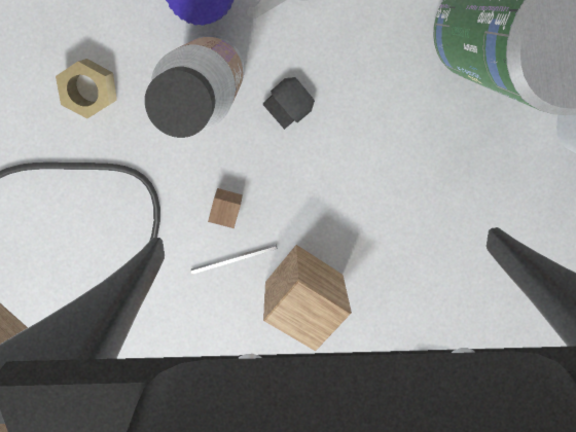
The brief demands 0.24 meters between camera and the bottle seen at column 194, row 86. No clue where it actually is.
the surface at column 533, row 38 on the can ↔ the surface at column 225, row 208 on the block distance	0.218 meters
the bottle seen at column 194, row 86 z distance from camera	0.214 meters
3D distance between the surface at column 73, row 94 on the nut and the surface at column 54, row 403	0.292 meters
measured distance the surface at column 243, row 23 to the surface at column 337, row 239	0.173 meters
